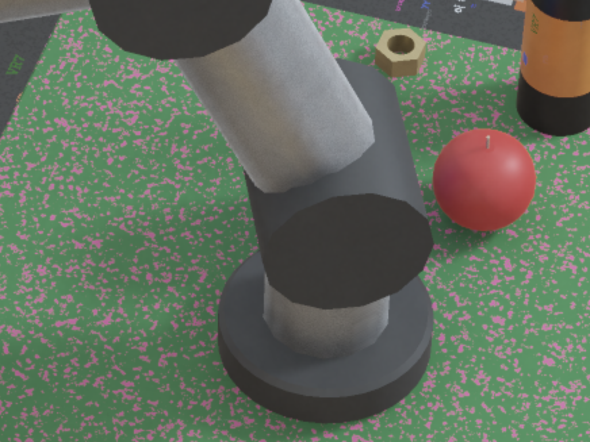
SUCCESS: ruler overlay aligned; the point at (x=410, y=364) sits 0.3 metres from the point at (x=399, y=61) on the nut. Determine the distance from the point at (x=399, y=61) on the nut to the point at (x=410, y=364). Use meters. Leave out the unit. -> 0.3
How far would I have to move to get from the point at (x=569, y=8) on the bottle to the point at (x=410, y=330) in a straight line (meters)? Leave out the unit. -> 0.26
